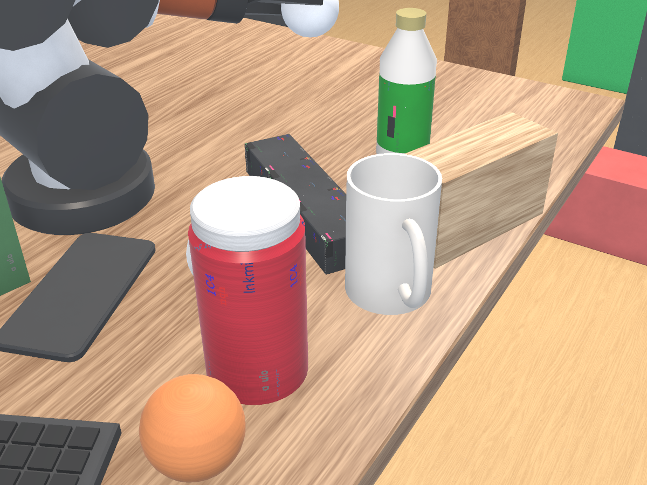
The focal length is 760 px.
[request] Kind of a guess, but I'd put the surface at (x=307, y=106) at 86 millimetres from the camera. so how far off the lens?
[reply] Roughly 942 millimetres
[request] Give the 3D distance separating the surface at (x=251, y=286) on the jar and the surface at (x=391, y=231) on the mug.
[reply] Roughly 144 millimetres
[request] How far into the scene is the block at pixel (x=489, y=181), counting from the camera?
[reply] Roughly 660 millimetres
